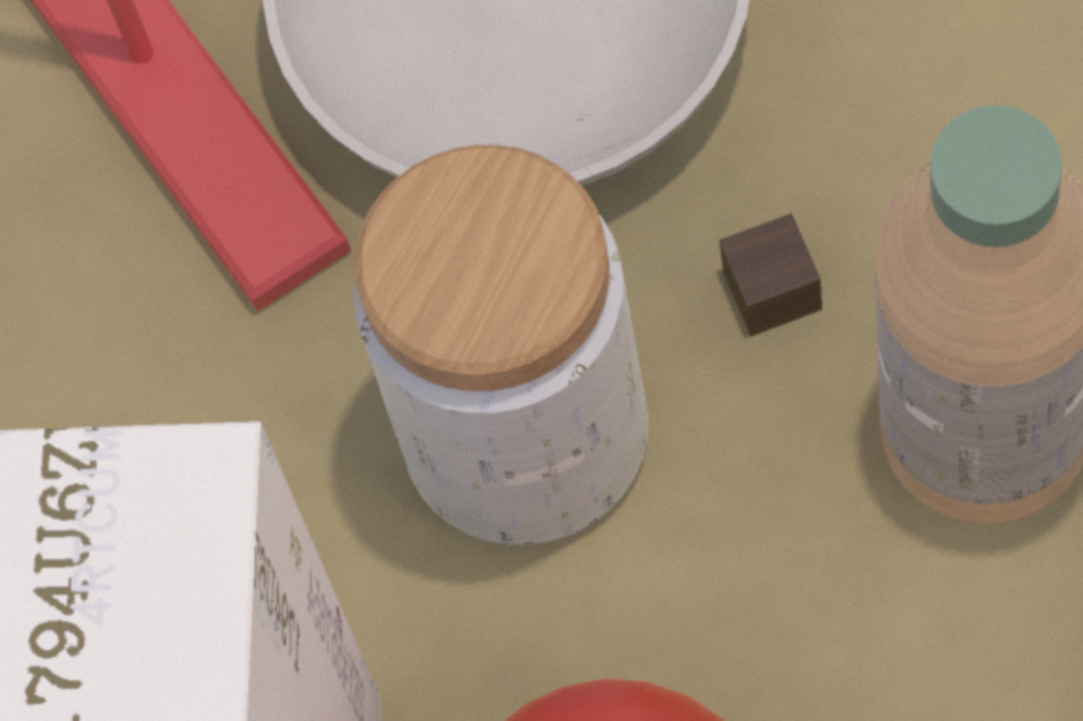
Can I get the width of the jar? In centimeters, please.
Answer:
About 6.2 cm.
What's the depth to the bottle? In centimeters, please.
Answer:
About 88.2 cm.
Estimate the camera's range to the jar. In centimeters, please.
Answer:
About 88.3 cm.
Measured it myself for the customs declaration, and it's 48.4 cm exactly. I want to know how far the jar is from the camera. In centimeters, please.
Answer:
48.4 cm.
